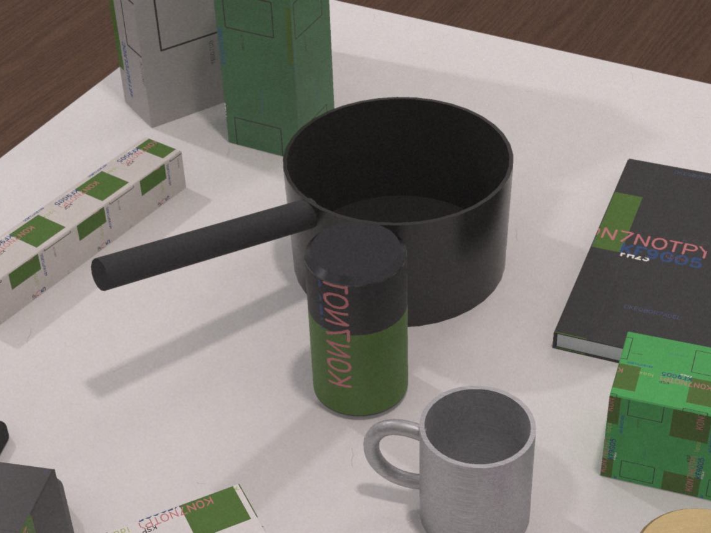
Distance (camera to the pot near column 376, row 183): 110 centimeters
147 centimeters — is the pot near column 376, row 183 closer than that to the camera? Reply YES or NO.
YES
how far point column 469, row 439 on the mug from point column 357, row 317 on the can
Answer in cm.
about 10 centimeters
